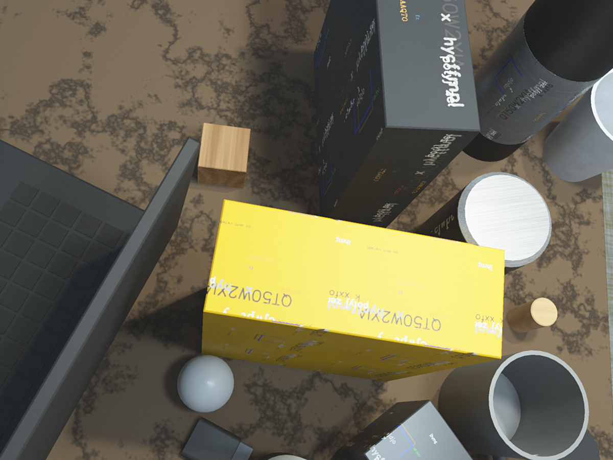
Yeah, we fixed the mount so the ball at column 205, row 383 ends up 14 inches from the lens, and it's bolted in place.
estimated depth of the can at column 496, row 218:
14.1 inches
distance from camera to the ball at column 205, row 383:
14 inches
